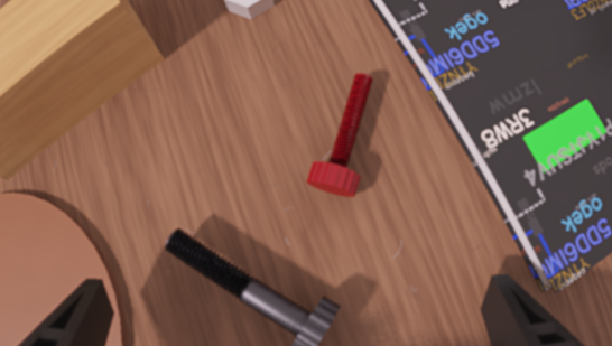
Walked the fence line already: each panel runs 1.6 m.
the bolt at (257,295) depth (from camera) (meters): 0.13
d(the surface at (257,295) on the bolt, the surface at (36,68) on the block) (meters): 0.09
